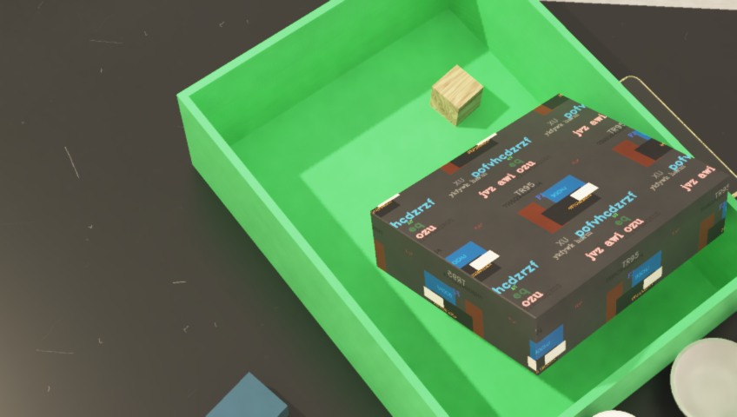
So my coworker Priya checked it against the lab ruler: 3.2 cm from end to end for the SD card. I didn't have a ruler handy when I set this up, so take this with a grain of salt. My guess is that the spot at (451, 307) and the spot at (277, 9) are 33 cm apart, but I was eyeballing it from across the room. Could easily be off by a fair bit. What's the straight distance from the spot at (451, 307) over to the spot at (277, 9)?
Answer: 40.6 cm
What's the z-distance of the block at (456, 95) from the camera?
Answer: 111.8 cm
